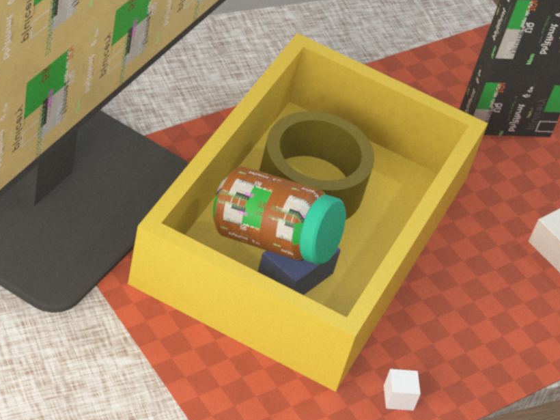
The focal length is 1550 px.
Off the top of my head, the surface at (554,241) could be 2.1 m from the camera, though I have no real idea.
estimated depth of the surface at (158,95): 1.49 m
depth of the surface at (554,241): 1.42 m
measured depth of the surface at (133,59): 1.35 m
